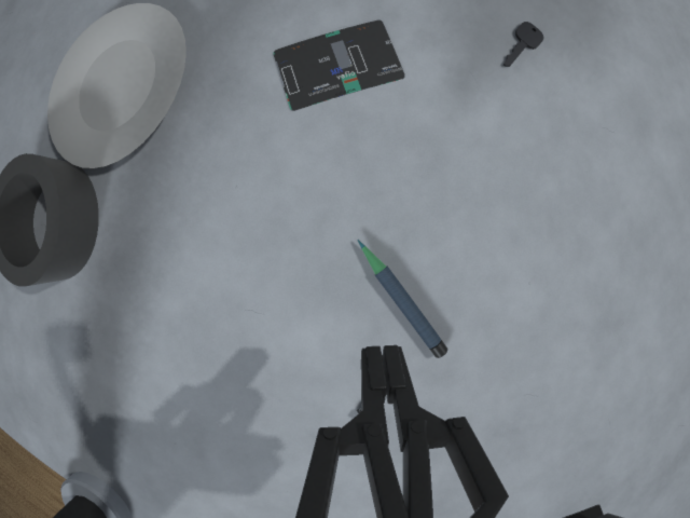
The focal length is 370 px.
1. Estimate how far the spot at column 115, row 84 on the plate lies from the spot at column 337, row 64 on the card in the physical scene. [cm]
Around 18.8 centimeters.
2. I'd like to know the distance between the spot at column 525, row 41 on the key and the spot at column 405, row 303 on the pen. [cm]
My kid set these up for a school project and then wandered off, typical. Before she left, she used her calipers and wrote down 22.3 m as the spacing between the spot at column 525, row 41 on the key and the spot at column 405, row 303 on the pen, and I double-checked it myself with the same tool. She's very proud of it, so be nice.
22.3 m can't be right. It looks like about 22.3 centimeters.
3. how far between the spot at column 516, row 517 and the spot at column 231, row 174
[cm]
Looks like 38.5 centimeters.
